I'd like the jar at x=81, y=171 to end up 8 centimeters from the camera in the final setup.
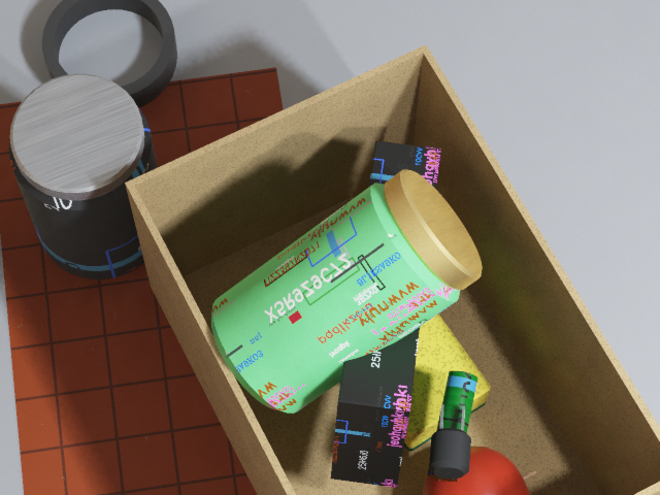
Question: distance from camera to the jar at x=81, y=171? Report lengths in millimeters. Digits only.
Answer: 1060

